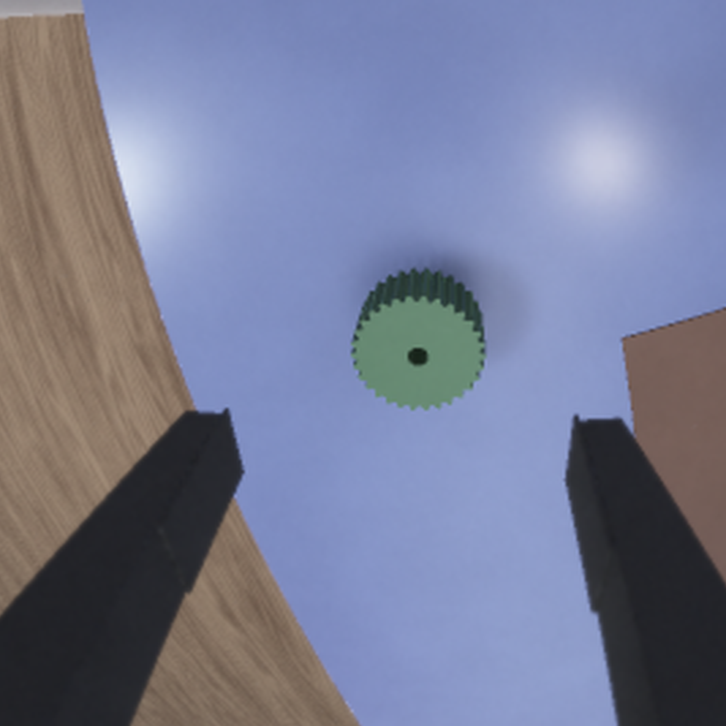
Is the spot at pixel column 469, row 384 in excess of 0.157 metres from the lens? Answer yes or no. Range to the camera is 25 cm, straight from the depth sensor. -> yes
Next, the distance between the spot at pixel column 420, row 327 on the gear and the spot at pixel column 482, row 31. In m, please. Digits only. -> 0.122
